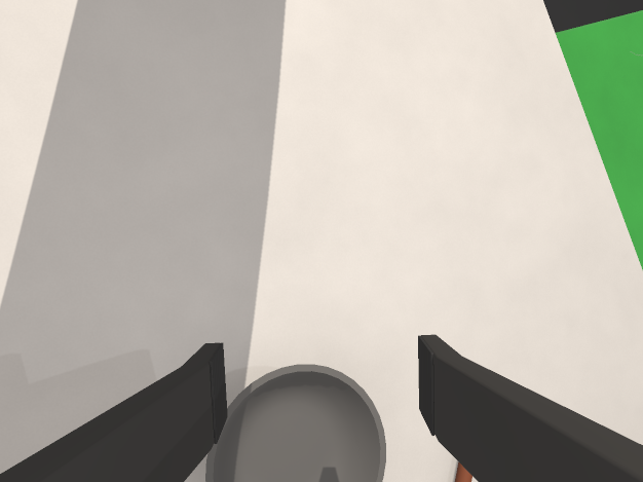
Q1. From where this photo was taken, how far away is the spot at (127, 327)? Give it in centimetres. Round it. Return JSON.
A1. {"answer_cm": 21}

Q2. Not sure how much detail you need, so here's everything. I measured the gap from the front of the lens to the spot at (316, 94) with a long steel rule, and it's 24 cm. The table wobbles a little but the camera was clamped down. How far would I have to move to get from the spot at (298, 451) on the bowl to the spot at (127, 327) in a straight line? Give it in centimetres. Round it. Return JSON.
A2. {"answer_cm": 9}

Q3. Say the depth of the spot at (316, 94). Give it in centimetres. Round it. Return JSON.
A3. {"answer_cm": 24}

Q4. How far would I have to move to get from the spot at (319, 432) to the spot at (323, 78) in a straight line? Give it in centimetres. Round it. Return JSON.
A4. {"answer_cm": 17}

